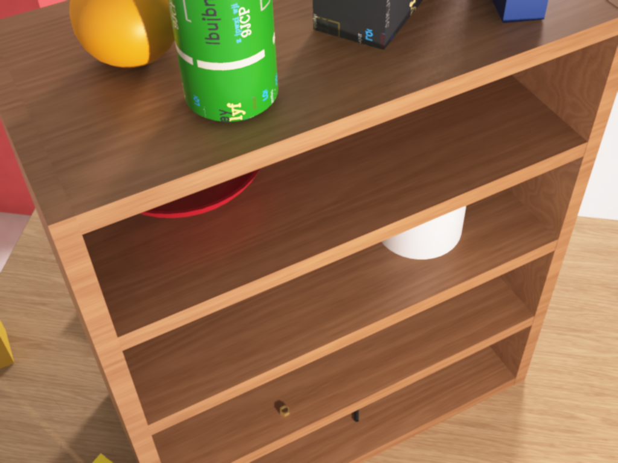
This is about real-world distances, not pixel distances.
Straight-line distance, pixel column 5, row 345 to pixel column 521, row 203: 0.67 m.
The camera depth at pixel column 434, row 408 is 1.02 m.
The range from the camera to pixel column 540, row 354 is 1.09 m.
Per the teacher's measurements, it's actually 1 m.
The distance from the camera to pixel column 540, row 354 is 1 m.
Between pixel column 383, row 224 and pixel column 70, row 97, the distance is 0.25 m.
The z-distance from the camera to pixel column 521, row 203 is 0.81 m.
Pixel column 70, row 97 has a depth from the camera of 0.55 m.
